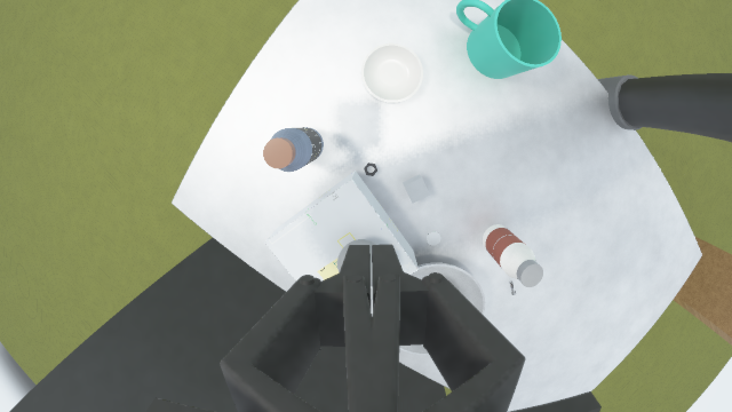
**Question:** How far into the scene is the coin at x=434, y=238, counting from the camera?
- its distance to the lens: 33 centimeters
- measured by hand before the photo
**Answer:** 33 centimeters

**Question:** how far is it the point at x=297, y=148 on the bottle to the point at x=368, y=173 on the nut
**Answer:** 9.5 centimeters

